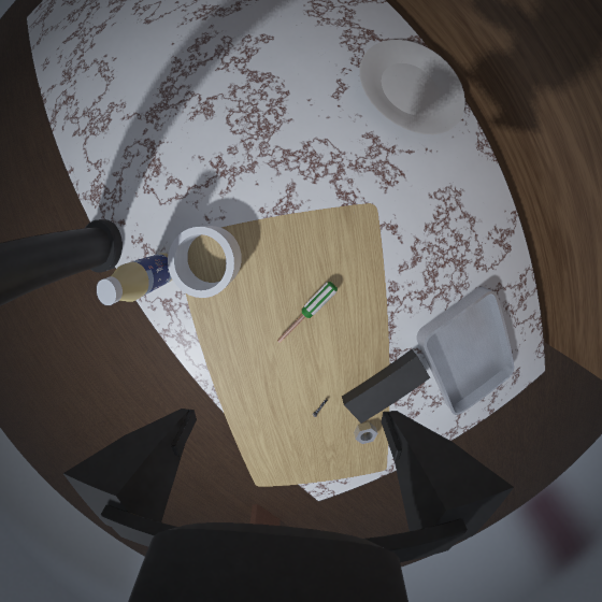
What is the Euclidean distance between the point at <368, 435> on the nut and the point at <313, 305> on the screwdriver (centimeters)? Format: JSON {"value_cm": 29.7}
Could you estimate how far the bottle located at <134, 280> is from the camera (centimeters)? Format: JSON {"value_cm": 27.9}
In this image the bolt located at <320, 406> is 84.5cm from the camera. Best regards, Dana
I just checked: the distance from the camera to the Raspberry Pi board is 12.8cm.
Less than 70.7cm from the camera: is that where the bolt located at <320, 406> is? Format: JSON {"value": false}
